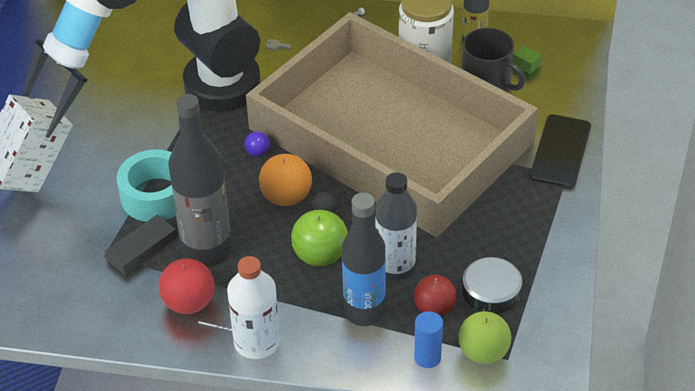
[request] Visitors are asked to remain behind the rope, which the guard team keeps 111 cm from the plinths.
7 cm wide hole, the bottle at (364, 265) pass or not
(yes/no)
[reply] yes
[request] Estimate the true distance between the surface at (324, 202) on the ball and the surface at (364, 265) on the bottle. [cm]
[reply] about 24 cm
